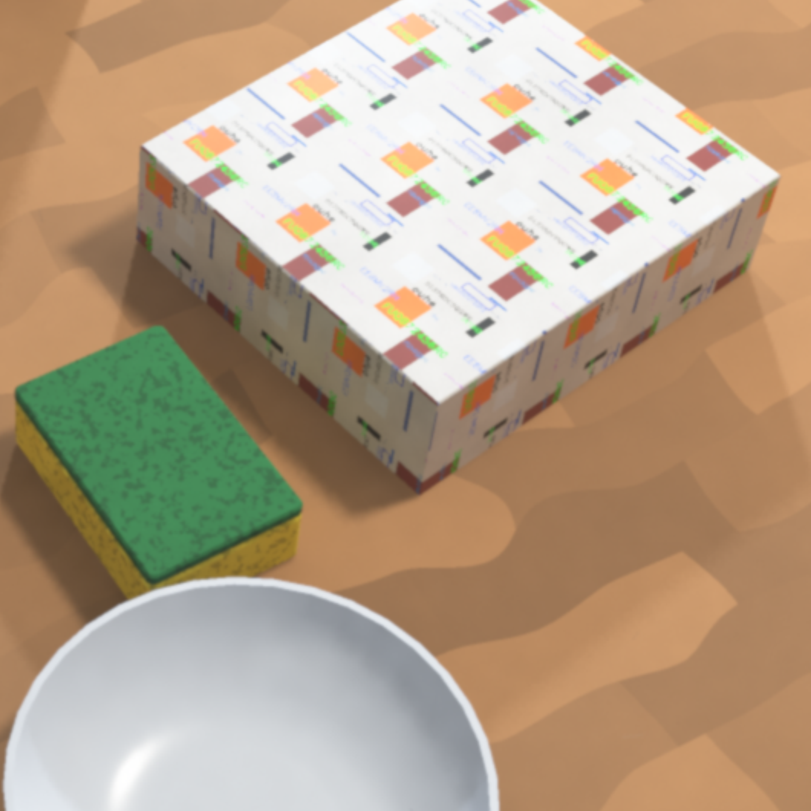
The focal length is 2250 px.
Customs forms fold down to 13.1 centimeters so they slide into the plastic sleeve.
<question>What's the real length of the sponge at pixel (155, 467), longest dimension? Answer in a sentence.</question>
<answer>I make the sponge at pixel (155, 467) about 10.9 centimeters.</answer>
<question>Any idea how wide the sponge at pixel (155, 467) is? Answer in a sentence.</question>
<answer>That'd be about 7.5 centimeters.</answer>
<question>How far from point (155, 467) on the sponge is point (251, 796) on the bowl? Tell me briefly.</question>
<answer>Close to 13.3 centimeters.</answer>
